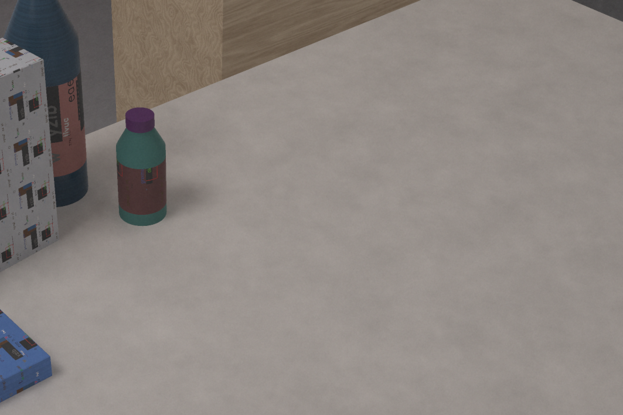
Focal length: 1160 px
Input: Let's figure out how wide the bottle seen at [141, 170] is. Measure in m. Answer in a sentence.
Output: I'd estimate 0.05 metres.
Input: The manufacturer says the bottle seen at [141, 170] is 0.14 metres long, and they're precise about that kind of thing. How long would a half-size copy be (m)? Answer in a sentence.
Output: It works out to 0.07 metres.
